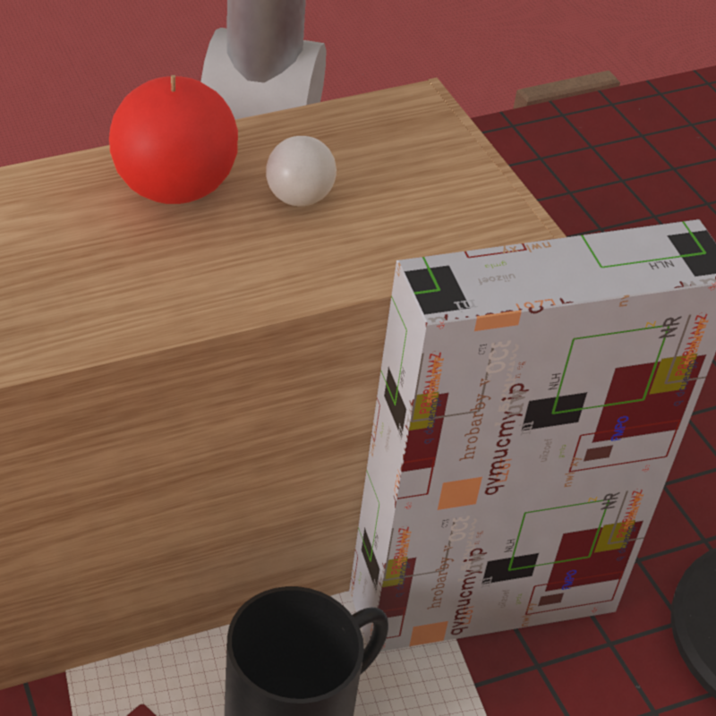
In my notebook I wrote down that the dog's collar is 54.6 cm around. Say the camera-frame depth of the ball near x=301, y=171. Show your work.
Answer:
Real size ~ 4.2 cm
Edges: (266, 170), (336, 170)
Size in pixels = 336 - 266 = 70 px
Focal length ~ 1390 px
Depth = focal length * real size / size in pixels = 1390 * 4.2 / 70 = 83.4 cm
